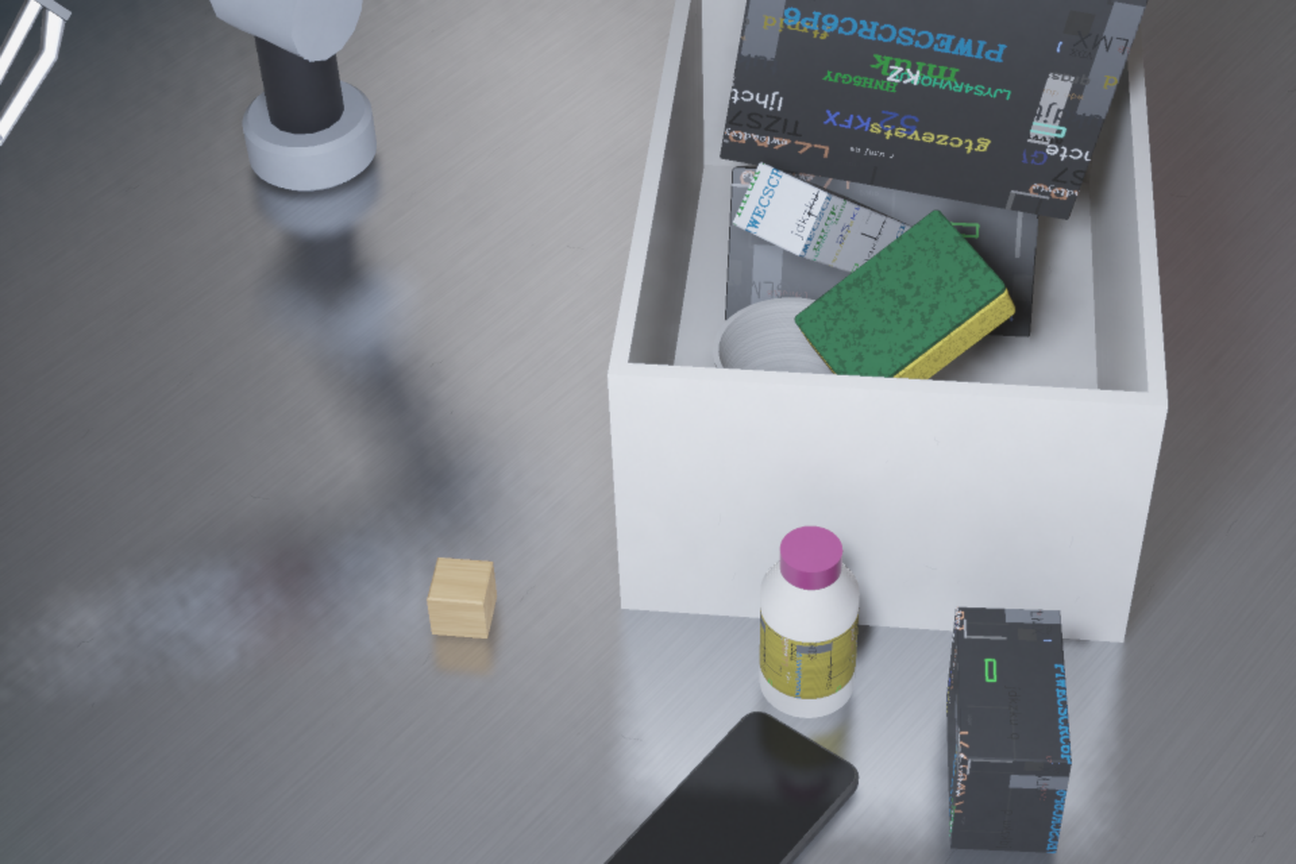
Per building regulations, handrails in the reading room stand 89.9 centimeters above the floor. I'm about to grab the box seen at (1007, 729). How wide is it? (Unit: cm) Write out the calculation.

Depth ≈ 103.5 cm
Endpoints: (948, 729), (1068, 729)
Span in pixels = 1068 - 948 = 120 px
Focal length ≈ 2240 px
Actual span = depth × span in pixels / focal length = 103.5 × 120 / 2240 = 5.5 cm
